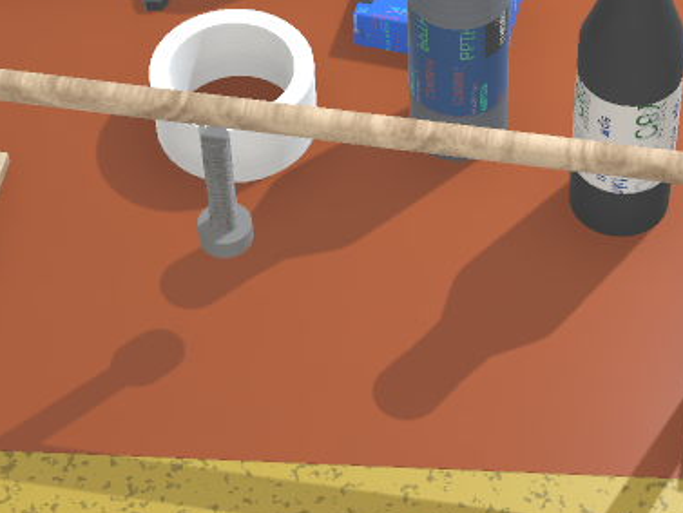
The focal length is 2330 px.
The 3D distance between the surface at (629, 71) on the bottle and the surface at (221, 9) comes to 1 foot.
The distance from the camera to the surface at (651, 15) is 4.1 feet.
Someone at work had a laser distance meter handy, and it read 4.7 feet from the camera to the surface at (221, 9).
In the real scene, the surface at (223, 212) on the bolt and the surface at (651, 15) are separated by 0.8 feet, point to point.
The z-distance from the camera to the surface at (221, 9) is 4.7 feet.
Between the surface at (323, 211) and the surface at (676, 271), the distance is 0.7 feet.
